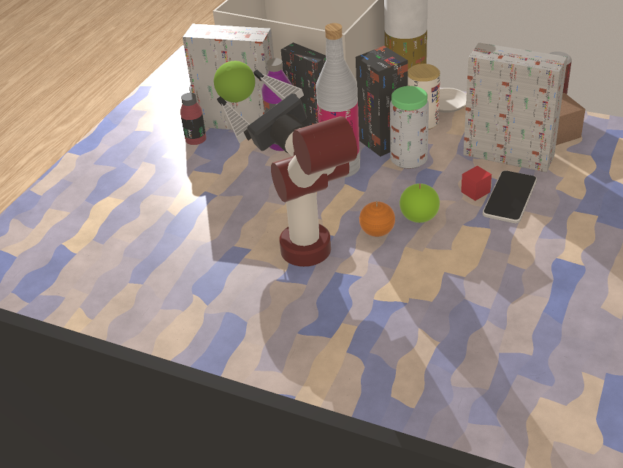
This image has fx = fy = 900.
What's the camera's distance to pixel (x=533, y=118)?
1.66 m
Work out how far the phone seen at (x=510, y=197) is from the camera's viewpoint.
1.65 m
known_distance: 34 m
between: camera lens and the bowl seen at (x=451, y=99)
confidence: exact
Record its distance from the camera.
About 1.93 m, going by the photo. Is 34 m a typo?
